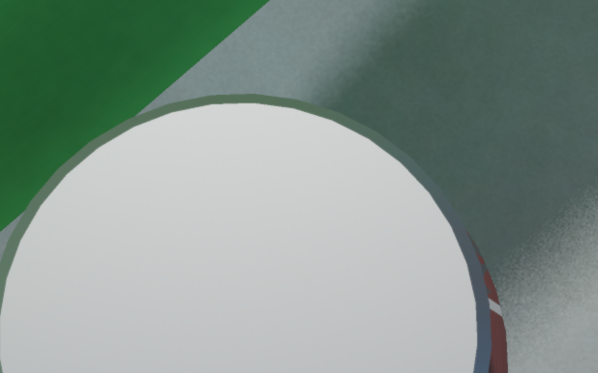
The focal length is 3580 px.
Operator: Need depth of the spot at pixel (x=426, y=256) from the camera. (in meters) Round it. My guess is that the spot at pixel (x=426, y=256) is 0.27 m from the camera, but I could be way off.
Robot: roughly 0.49 m
